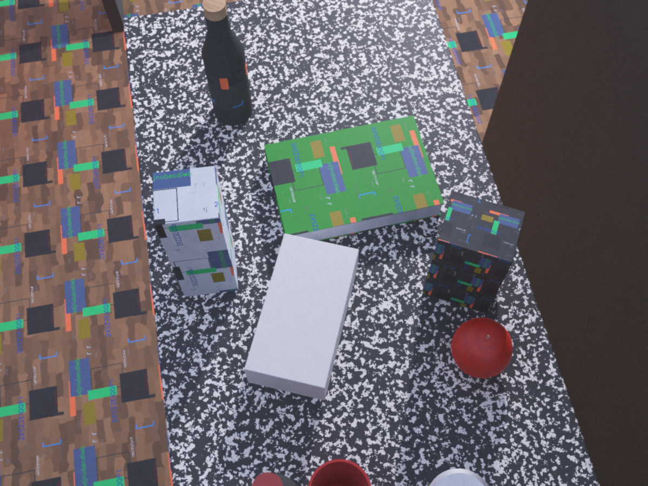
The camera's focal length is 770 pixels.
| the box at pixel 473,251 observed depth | 0.914 m. |
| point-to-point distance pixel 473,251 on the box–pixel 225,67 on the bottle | 0.433 m. |
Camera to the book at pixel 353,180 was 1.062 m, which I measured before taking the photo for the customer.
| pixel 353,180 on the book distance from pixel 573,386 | 0.74 m. |
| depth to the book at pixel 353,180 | 1.062 m. |
